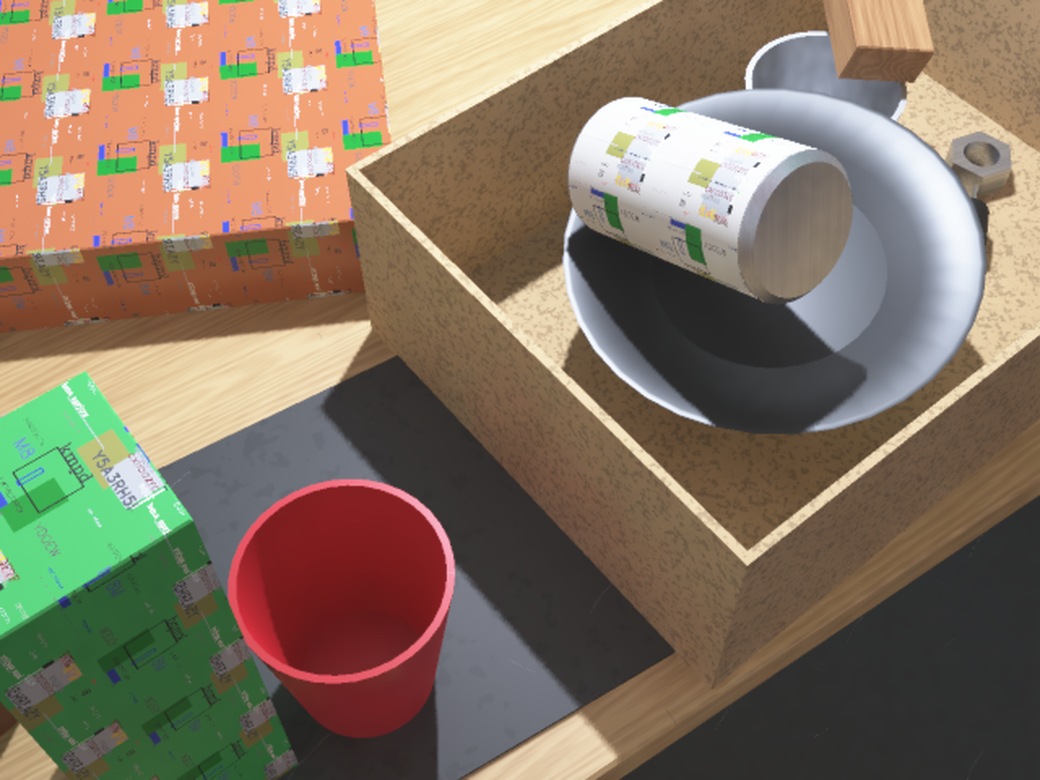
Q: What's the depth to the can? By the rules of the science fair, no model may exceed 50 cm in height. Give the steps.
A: Physical size: about 6.3 cm
Opposite edges: (685, 267), (732, 125)
Size in pixels = sqrt((732 - 685)^2 + (267 - 125)^2) = 150 px
Focal length: about 1310 px
Distance from the camera = focal length * physical size / size in pixels = 1310 * 6.3 / 150 = 55.0 cm
